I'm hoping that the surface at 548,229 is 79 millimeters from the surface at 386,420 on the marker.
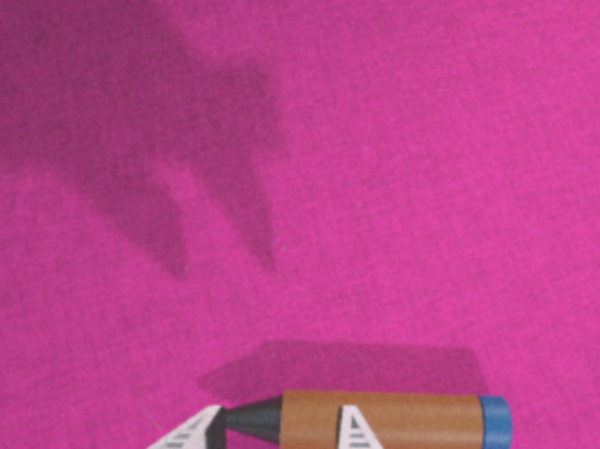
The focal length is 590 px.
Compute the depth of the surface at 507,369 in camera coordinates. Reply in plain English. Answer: About 197 millimeters from the camera.
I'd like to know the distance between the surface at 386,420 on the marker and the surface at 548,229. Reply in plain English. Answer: 98 millimeters
